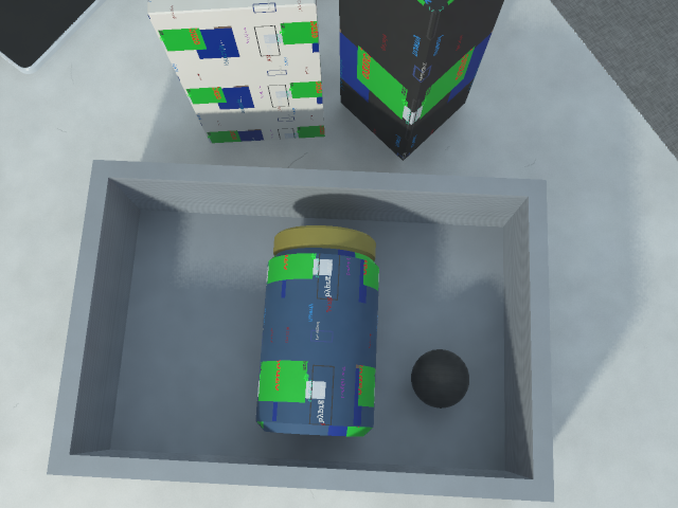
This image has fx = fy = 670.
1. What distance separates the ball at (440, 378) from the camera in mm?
441 mm
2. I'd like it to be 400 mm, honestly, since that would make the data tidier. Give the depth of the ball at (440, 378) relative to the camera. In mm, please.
441 mm
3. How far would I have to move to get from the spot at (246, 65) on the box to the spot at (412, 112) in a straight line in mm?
112 mm
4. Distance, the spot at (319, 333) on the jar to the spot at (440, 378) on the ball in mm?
90 mm
